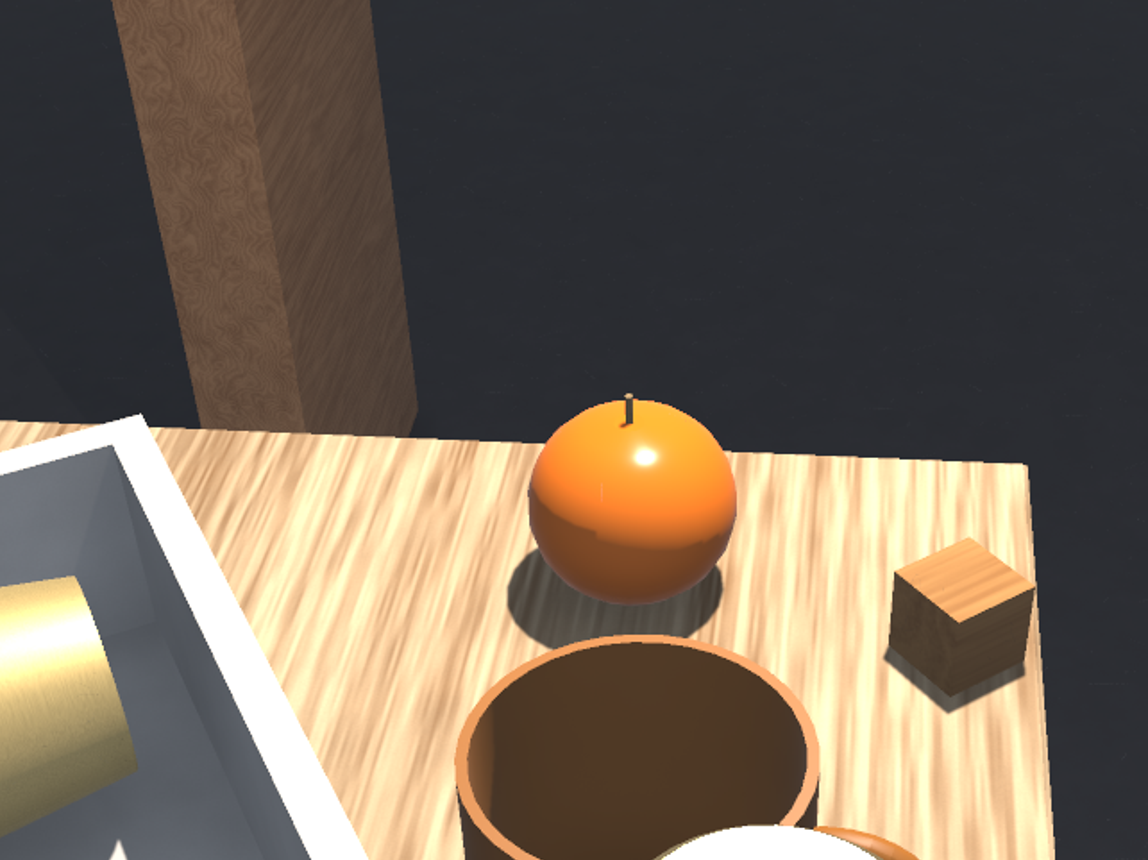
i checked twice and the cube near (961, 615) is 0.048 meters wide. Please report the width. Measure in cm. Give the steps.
Real size = 4.8 cm (as stated)
Answer: 4.8 cm
